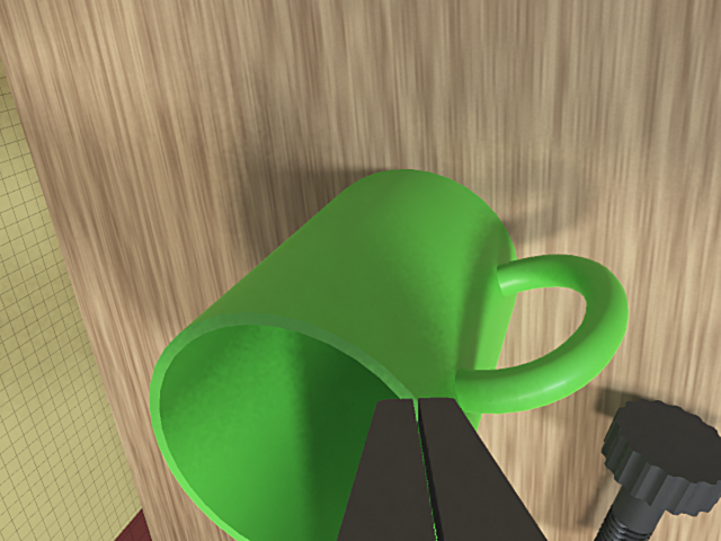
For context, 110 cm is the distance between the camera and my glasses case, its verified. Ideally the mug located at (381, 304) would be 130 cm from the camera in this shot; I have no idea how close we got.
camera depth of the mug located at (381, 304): 14 cm
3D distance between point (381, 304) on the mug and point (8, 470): 67 cm
